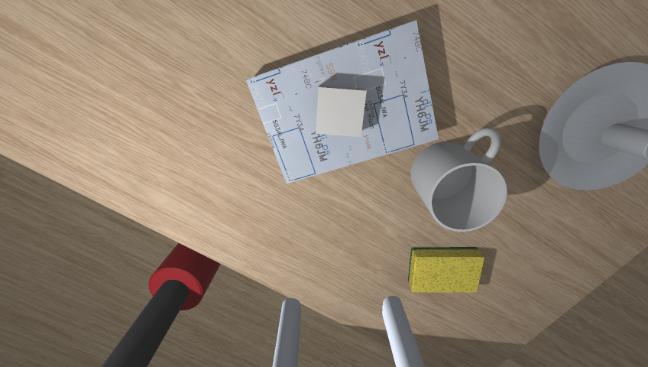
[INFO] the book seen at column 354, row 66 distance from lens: 357 millimetres
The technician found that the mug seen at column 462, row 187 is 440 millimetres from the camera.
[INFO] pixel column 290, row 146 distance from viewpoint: 392 millimetres
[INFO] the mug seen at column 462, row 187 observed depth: 440 millimetres
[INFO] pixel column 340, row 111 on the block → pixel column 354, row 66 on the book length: 56 millimetres
